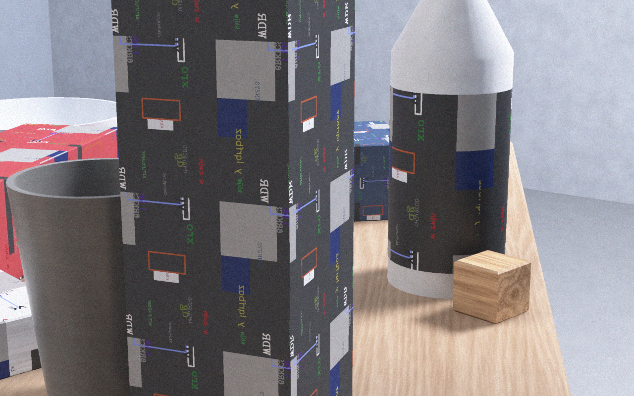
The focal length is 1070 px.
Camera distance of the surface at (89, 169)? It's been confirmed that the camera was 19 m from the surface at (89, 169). 19 m can't be right. It looks like about 19.3 inches.
